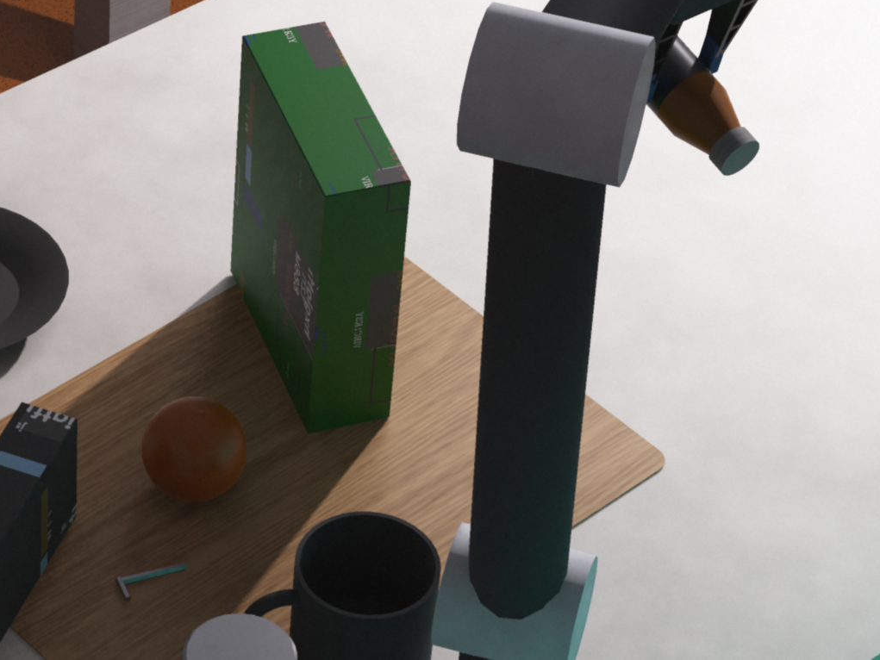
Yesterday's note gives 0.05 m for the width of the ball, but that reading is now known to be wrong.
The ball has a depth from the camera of 2.34 m.
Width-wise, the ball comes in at 0.07 m.
